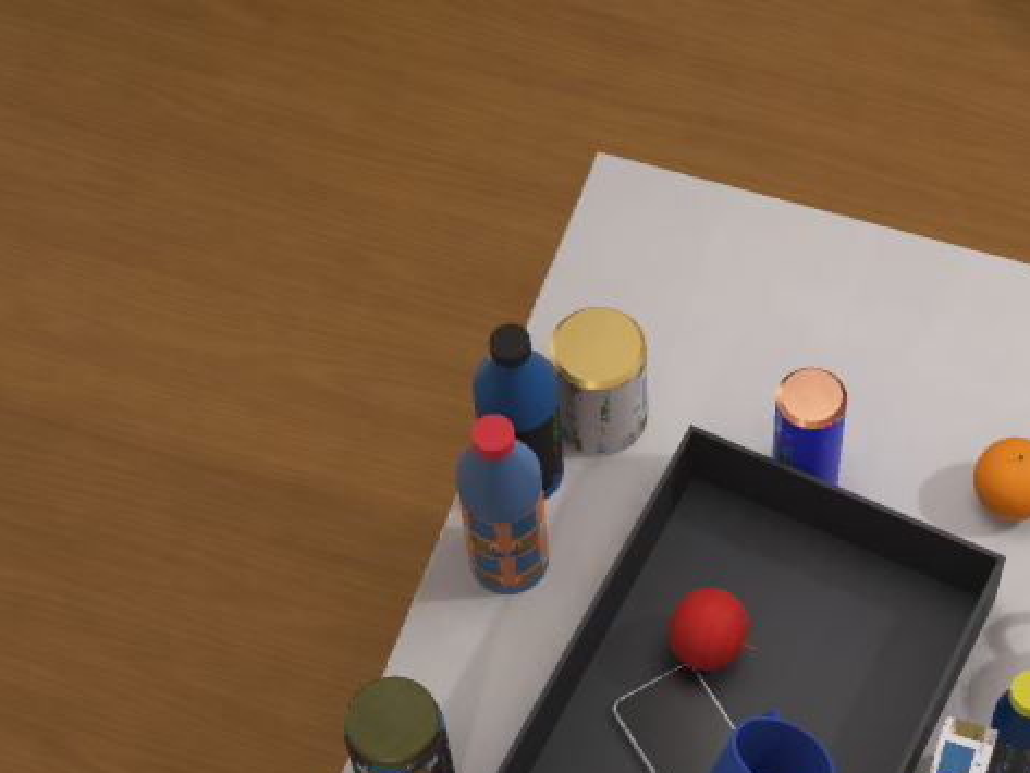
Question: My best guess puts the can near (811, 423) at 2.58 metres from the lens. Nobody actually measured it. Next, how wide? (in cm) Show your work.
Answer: Depth ≈ 185.6 cm
Endpoints: (775, 420), (844, 428)
Span in the image = √((844 - 775)² + (428 - 420)²) = 69 px
Focal length ≈ 2500 px
Physical span = depth · span in the image / focal length = 185.6 · 69 / 2500 = 5.1 cm
